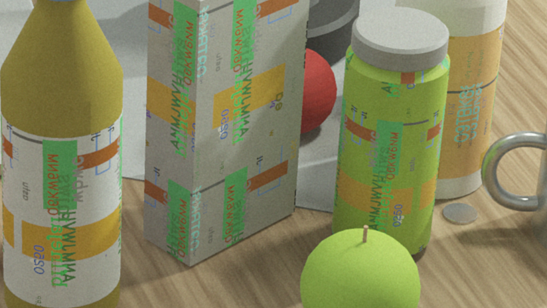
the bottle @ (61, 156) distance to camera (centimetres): 105.9
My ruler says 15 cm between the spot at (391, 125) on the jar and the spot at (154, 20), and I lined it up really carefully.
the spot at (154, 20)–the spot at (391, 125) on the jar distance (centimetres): 15
